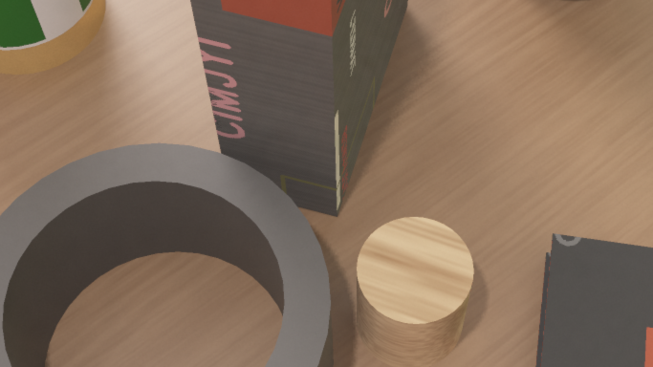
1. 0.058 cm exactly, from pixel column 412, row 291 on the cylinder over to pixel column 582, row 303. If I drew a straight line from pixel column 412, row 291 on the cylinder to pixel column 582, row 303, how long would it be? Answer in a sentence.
Roughly 0.058 meters. The 0.058 cm figure must have the wrong number or unit.
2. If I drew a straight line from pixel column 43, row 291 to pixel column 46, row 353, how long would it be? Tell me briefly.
Just about 0.024 meters.
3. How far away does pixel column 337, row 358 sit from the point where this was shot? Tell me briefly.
It's roughly 0.364 meters from the lens.
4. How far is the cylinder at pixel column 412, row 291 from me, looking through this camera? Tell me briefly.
It's 0.333 meters away.
